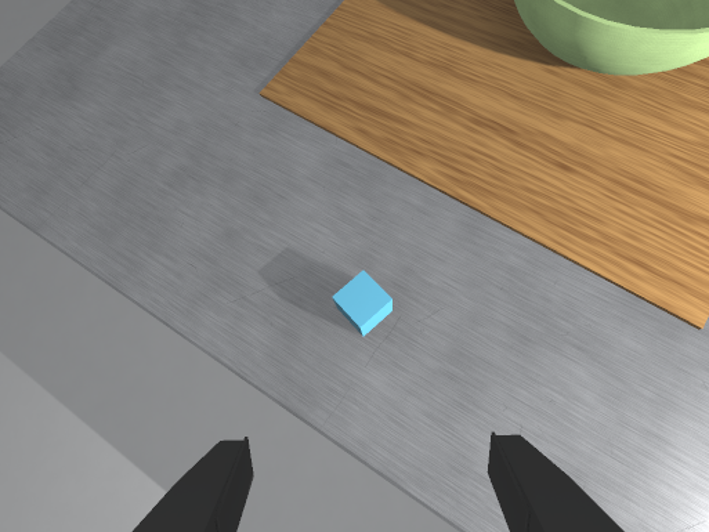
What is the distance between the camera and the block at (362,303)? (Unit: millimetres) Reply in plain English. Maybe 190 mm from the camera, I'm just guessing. Estimated at 223 mm.
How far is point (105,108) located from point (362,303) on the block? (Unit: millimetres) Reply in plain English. Around 266 mm.
